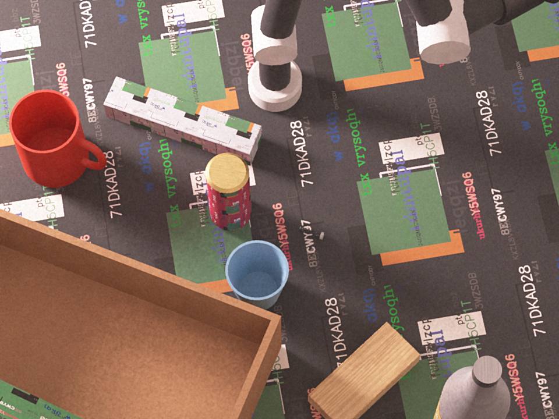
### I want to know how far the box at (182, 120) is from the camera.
214 centimeters

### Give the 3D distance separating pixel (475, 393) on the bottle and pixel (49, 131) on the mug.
71 centimeters

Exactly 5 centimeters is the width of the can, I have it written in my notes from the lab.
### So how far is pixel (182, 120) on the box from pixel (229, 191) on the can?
17 centimeters

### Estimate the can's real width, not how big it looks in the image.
5 centimeters

